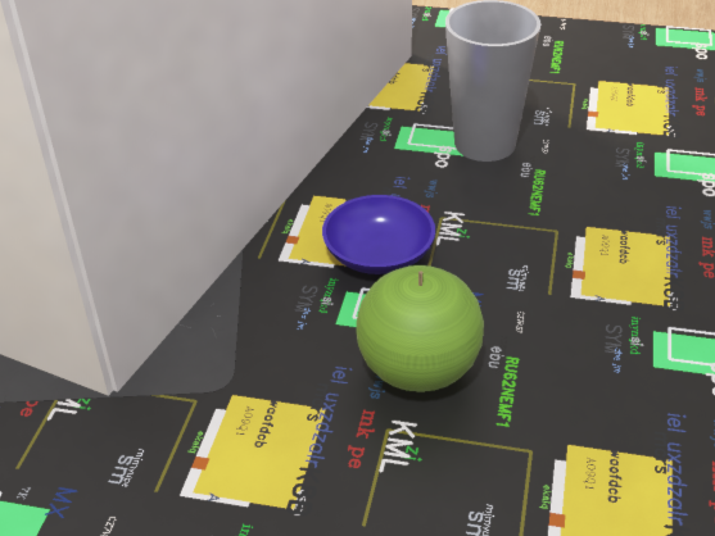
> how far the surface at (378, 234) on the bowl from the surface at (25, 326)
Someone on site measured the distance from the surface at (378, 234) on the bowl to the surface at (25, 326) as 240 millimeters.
240 millimeters
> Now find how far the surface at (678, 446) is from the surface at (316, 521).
approx. 204 millimeters
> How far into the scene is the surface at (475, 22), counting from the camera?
approx. 765 millimeters
